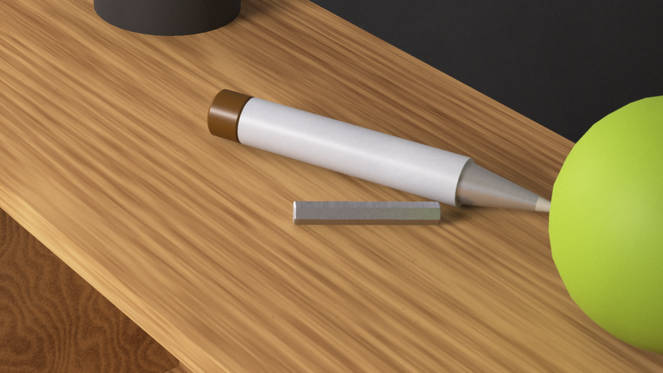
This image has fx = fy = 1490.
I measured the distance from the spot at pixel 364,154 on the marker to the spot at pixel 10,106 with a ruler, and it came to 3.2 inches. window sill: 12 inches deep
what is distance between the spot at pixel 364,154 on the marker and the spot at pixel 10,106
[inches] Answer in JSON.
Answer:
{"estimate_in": 3.2}
